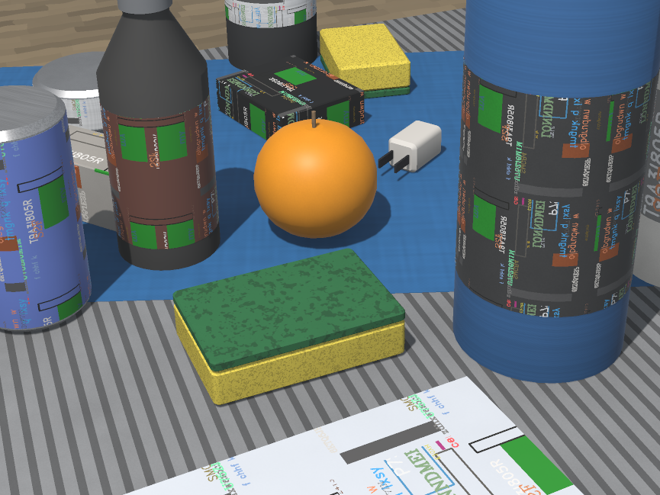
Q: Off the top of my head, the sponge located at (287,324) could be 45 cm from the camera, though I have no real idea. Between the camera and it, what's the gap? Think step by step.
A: Real size ~ 10.9 cm
Opposite edges: (186, 351), (390, 293)
Size in the image = sqrt((390 - 186)**2 + (351 - 293)**2) = 212 px
Focal length ~ 1100 px
Depth = focal length * real size / size in the image = 1100 * 10.9 / 212 = 56.6 cm
